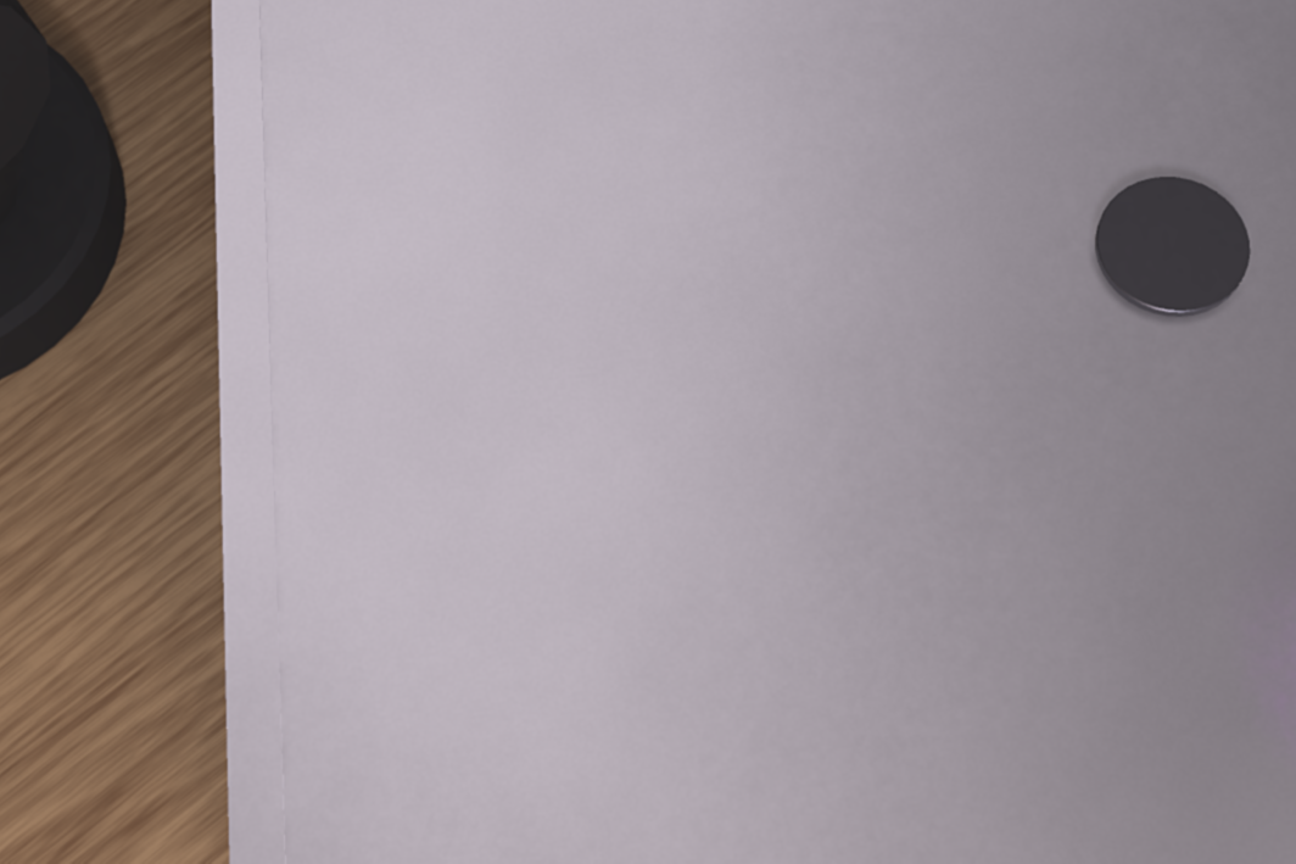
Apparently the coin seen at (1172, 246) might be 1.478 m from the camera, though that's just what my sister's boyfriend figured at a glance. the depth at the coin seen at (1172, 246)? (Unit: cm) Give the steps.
Physical span ~ 2.5 cm
Edges: (1095, 246), (1249, 246)
Apparent span = 1249 - 1095 = 154 px
Focal length ~ 2370 px
Distance from the camera = focal length * physical span / apparent span = 2370 * 2.5 / 154 = 38.5 cm
